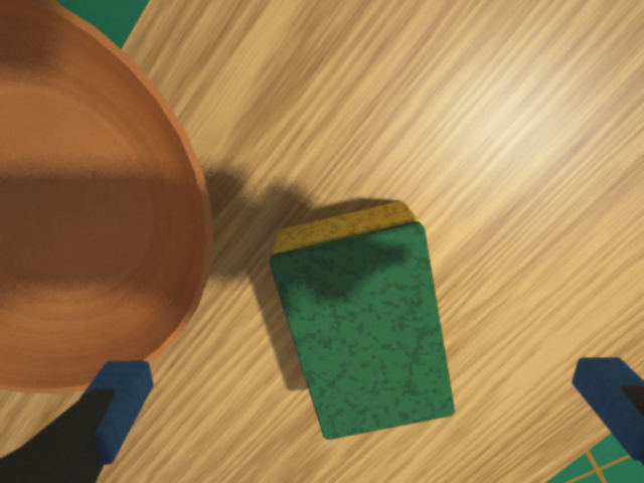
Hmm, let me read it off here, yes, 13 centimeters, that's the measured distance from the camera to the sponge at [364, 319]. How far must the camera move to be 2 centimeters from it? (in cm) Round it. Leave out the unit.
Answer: 11
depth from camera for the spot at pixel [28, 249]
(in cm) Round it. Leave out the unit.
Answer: 15
